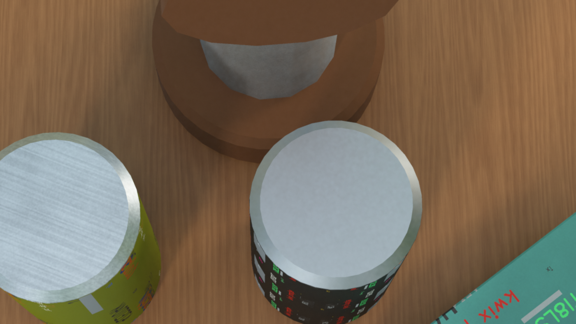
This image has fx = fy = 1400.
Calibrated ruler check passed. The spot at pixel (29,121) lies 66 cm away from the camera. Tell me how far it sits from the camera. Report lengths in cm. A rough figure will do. 66 cm
